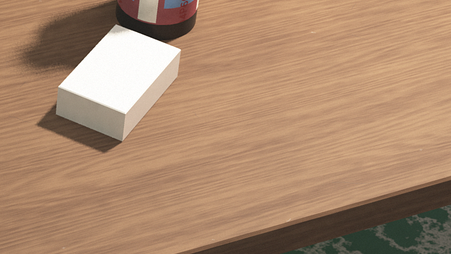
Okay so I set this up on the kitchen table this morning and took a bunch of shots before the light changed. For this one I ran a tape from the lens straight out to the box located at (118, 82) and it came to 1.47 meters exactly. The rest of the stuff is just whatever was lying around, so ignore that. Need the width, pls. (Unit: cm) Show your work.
Depth = 147.0 cm (your figure)
Edges: (87, 55), (149, 108)
Size in the image = sqrt((149 - 87)^2 + (108 - 55)^2) = 82 px
Focal length ≈ 2010 px
Actual size = depth * size in the image / focal length = 147.0 * 82 / 2010 = 6.0 cm
